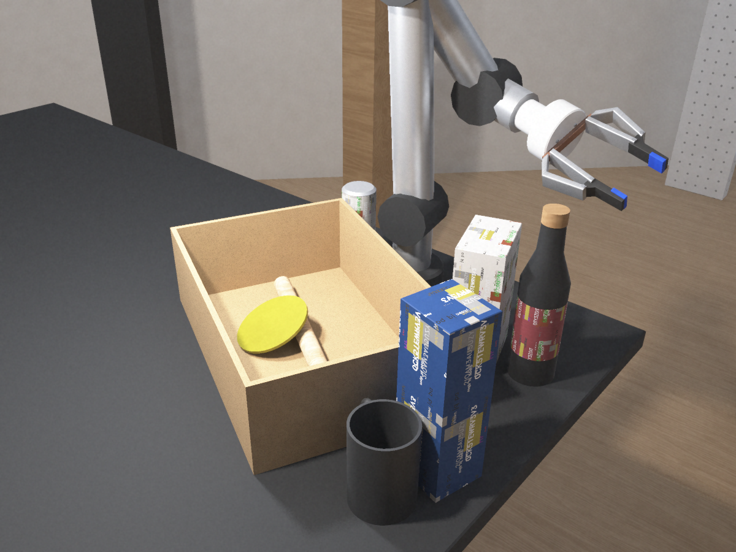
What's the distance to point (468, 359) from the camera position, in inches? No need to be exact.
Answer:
26
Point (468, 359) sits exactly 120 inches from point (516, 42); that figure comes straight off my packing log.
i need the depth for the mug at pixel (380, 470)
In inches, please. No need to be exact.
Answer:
27
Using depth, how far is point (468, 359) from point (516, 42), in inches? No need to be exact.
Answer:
120
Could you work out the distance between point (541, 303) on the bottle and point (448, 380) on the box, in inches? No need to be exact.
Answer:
9
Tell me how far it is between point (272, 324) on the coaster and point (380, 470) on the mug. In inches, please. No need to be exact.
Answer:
14
